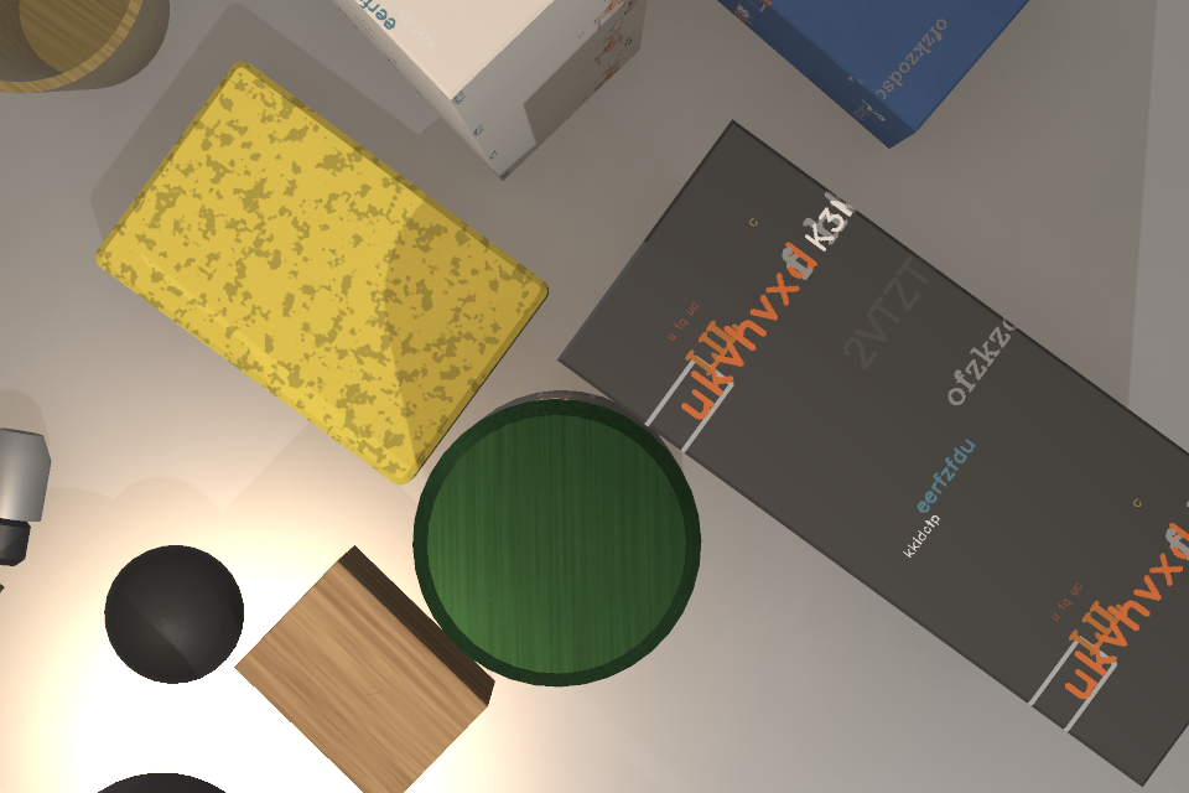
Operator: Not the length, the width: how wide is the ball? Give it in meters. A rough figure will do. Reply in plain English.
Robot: The ball has a width of 0.04 meters.
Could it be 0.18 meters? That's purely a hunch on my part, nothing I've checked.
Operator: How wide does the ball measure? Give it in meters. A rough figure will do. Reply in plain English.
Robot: The width across the ball works out to 0.04 meters.
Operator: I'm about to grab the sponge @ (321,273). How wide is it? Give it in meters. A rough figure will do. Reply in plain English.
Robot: Width-wise, the sponge @ (321,273) comes in at 0.07 meters.
